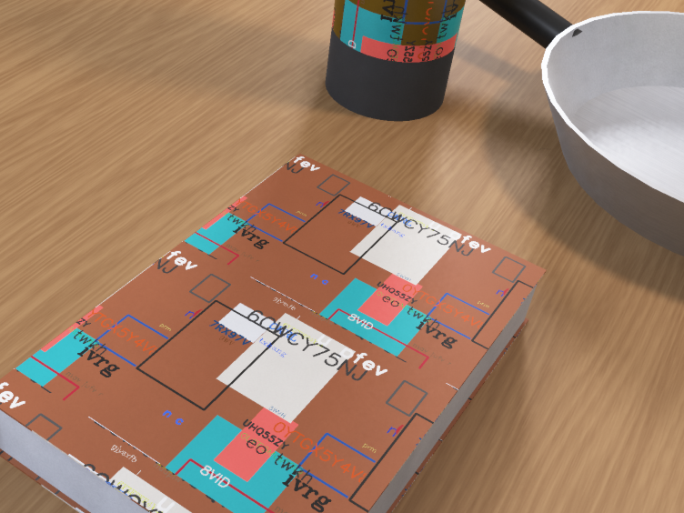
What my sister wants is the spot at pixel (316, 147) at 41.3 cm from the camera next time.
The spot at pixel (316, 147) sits 51.2 cm from the camera.
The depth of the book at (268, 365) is 34.1 cm.
